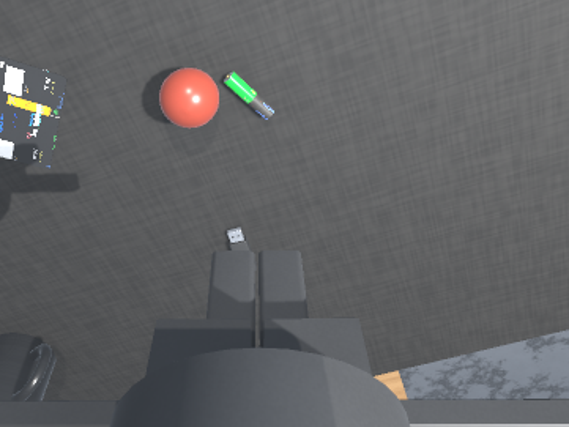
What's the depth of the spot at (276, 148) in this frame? I'd say 40.1 cm.
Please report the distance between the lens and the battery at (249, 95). Estimated at 35.9 cm.
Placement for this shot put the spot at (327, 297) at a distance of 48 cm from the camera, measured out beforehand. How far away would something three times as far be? Going by the figure you gave, it's 144 cm.
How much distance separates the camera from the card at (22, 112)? The depth is 33.8 cm.
